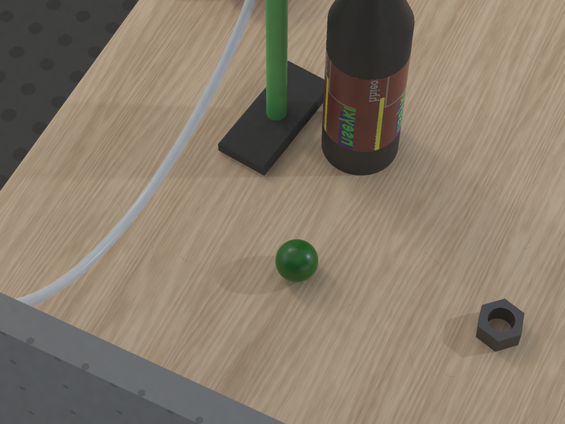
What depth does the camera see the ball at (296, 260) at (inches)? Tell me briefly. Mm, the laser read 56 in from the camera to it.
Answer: I'll go with the given 56 in.
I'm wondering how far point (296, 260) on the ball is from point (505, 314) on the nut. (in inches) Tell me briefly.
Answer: It comes to 8.7 in.
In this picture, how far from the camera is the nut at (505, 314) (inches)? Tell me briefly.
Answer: It's 56.1 in away.
